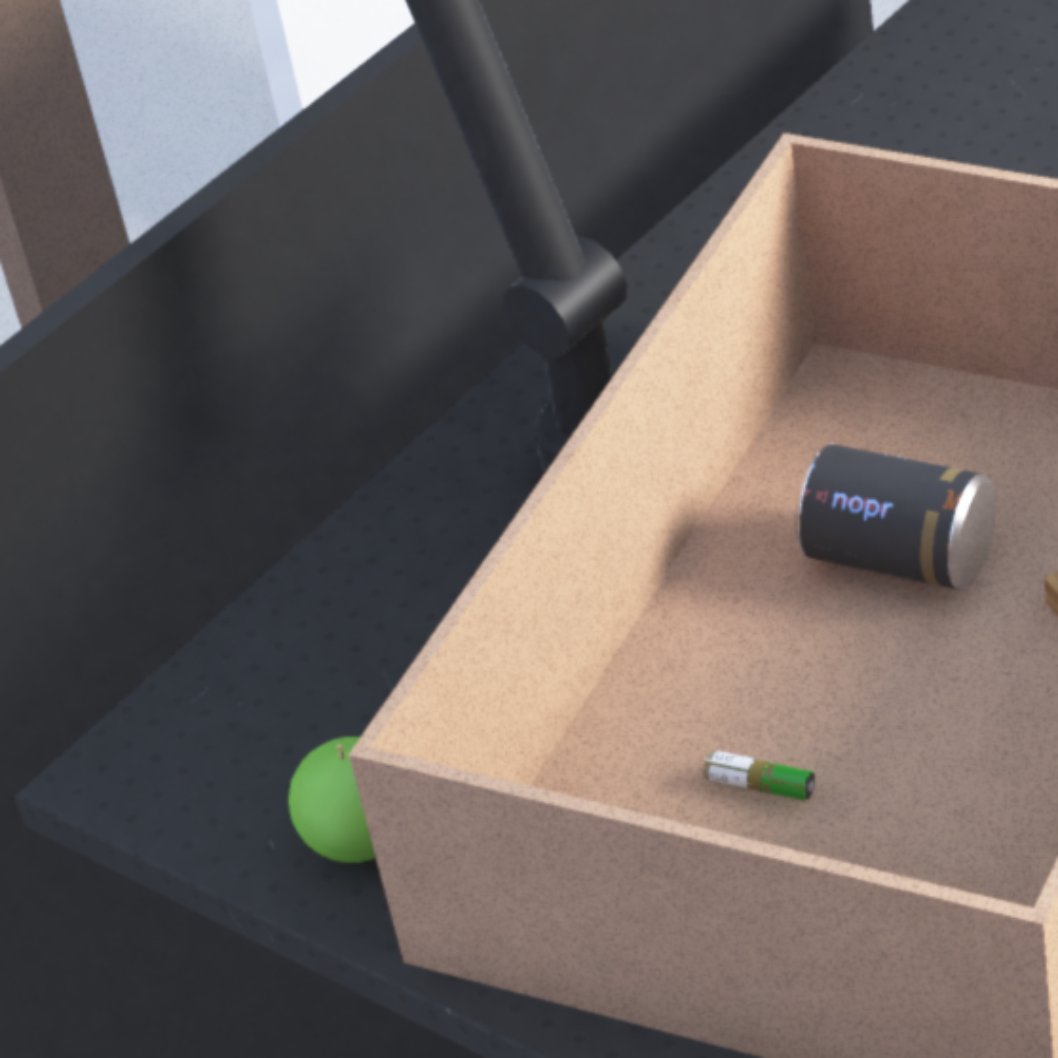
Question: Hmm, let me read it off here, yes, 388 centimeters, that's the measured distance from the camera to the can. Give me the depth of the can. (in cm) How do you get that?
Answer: Depth ≈ 388.0 cm (from the question)
So the depth is 388.0 cm.
